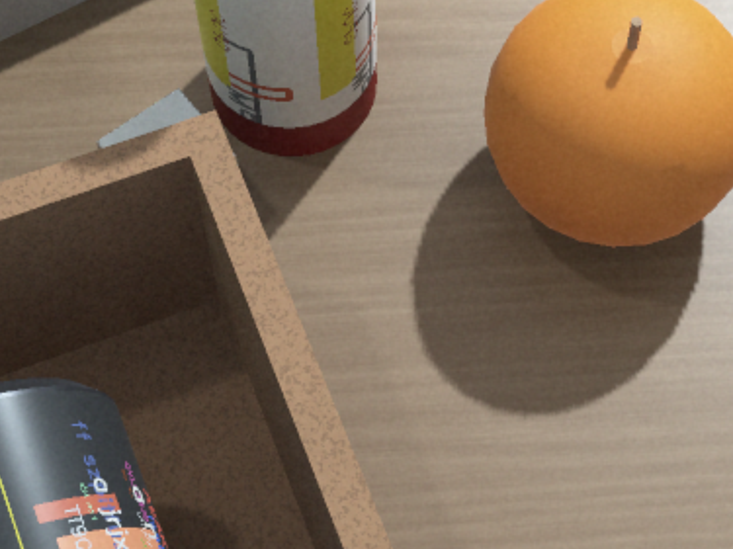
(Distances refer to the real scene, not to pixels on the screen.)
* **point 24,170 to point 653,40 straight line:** 6.5 inches
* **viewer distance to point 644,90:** 16.8 inches
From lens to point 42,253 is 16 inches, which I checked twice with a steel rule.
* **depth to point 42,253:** 16 inches
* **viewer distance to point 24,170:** 18.8 inches
